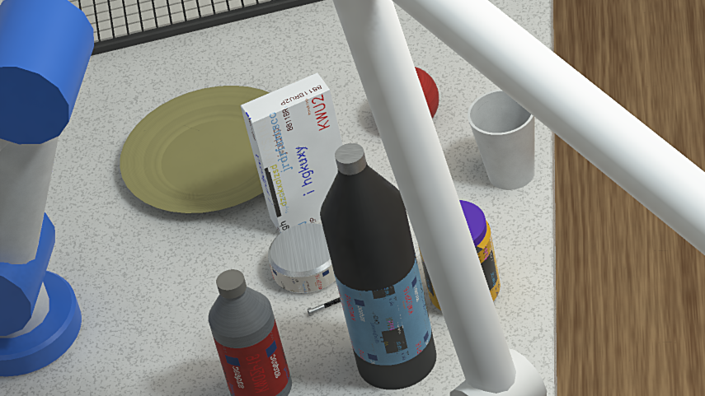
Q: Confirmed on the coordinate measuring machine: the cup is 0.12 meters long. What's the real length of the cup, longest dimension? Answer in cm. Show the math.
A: Real size ≈ 12.0 cm (from the question)
There's nothing to calculate: the length is 12.0 cm.
